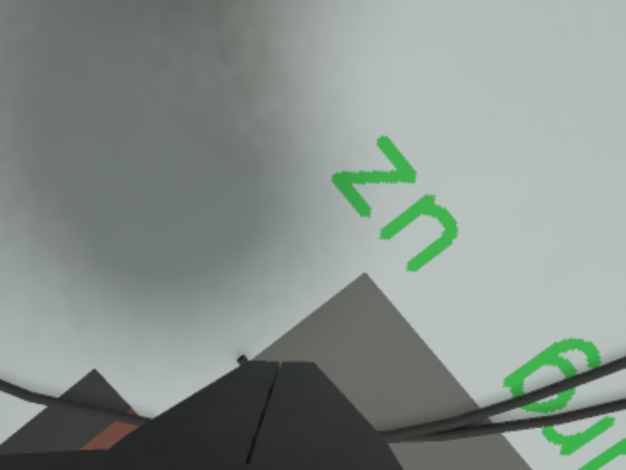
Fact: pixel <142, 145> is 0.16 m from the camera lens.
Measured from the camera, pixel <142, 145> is 0.16 m away.
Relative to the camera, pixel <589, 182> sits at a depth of 0.159 m.
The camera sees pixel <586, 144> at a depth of 0.156 m.
